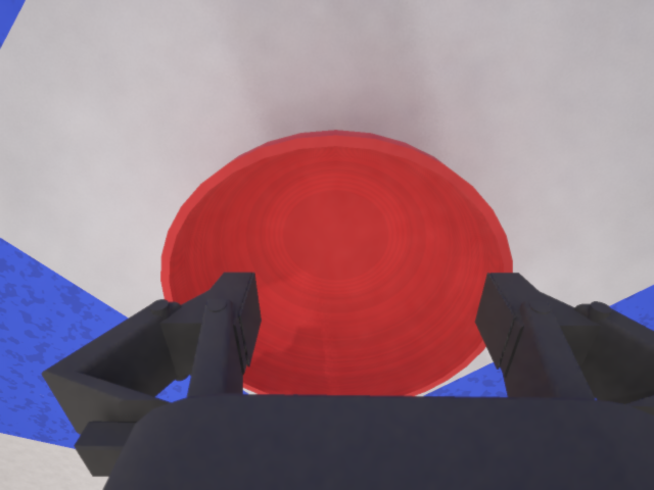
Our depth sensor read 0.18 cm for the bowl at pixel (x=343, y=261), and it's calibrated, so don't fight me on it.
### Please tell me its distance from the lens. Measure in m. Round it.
Roughly 0.18 m. The 0.18 cm figure must have the wrong number or unit.

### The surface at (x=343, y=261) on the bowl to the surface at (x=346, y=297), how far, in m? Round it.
0.02 m.

